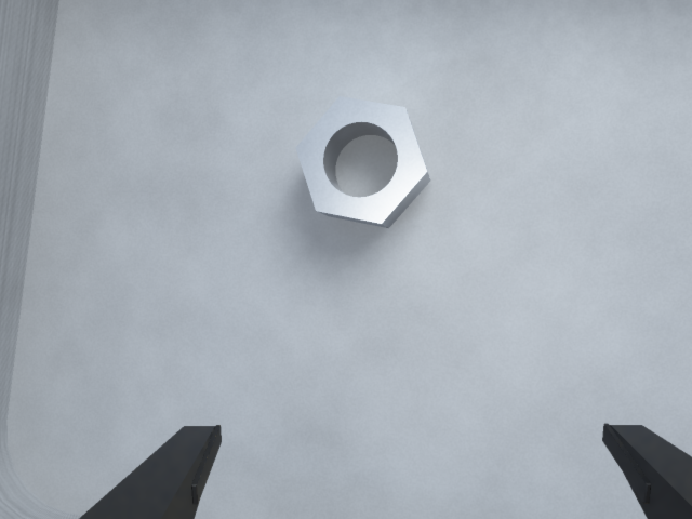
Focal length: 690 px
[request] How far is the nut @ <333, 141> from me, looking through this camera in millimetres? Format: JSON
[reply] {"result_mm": 231}
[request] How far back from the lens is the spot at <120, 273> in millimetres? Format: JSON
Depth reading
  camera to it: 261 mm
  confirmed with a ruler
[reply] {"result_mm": 261}
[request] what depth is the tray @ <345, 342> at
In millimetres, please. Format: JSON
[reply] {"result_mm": 245}
